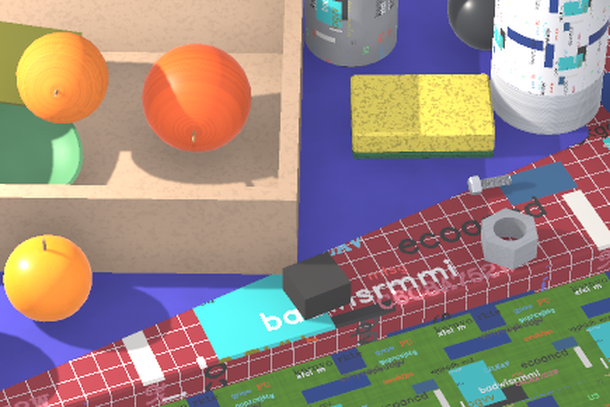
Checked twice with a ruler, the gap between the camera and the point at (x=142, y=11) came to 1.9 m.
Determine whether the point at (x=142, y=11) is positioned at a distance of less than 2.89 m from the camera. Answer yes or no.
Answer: Yes.
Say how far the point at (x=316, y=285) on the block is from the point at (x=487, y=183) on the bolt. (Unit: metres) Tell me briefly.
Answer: I get 0.18 m.
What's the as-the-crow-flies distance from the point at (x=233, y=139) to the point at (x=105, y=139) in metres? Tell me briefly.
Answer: It comes to 0.1 m.
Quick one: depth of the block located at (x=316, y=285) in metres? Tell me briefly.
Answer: That's 1.71 m.
